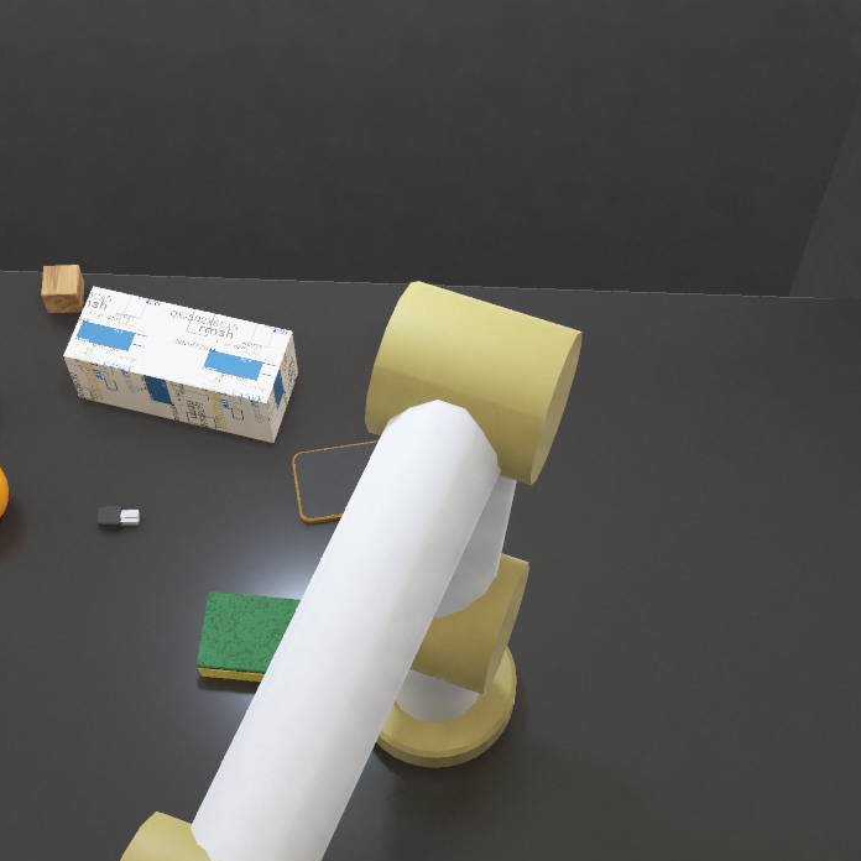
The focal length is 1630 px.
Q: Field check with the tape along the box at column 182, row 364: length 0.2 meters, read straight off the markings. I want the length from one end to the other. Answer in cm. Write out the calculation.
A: True span = 20.0 cm (from the question)
No estimate is needed, so the answer is 20.0 cm.
